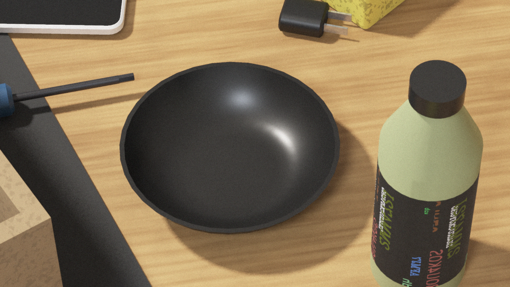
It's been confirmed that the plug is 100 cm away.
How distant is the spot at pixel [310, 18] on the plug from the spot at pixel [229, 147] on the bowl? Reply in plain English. It comes to 10.3 cm.
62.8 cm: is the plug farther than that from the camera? yes
